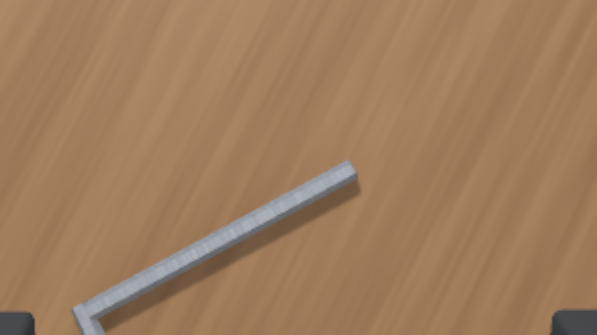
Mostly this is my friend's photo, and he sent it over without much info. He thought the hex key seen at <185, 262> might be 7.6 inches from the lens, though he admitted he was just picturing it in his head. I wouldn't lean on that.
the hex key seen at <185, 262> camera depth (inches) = 7.2
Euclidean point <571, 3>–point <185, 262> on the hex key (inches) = 3.7
